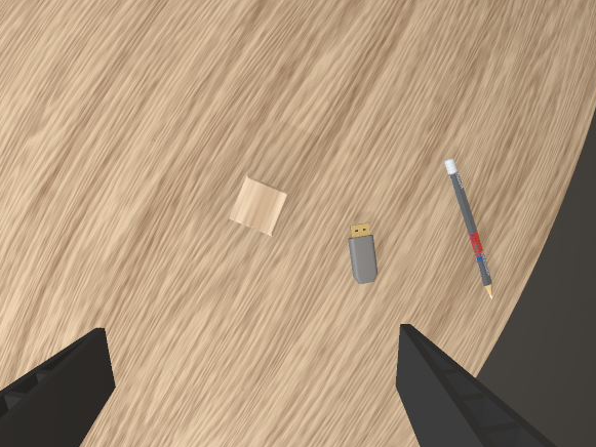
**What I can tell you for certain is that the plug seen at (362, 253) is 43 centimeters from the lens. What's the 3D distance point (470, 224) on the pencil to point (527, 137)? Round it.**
approx. 14 centimeters

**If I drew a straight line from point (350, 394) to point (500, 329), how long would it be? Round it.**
approx. 19 centimeters

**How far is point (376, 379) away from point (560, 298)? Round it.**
approx. 193 centimeters

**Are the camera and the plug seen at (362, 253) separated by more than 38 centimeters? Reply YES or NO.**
YES

